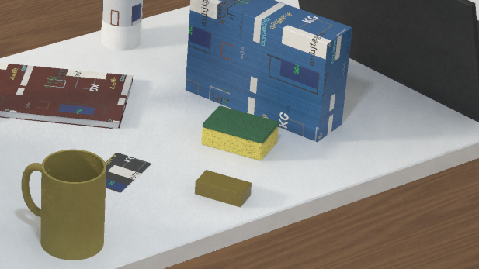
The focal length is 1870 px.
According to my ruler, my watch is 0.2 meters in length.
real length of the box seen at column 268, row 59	0.2 meters.
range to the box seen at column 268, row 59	2.5 meters.
